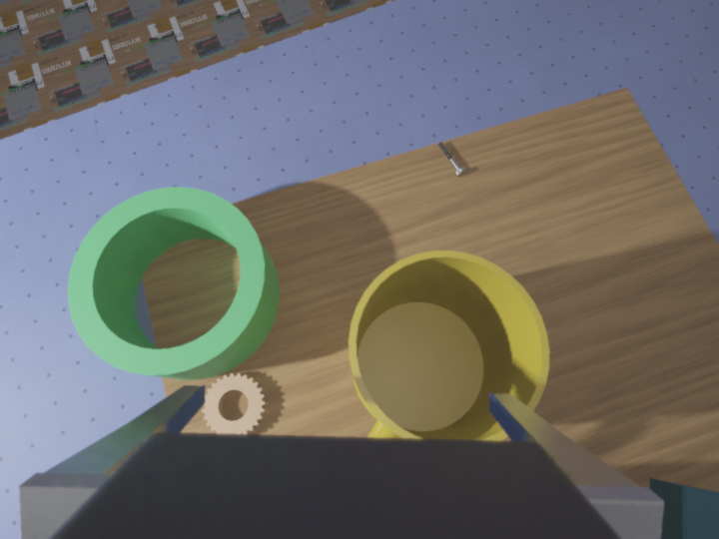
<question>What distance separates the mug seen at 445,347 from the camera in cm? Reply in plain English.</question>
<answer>Measured from the camera, the mug seen at 445,347 is 27.2cm away.</answer>
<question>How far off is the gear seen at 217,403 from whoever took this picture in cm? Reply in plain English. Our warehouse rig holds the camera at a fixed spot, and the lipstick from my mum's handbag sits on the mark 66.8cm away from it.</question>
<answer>The gear seen at 217,403 is at a depth of 25.9cm.</answer>
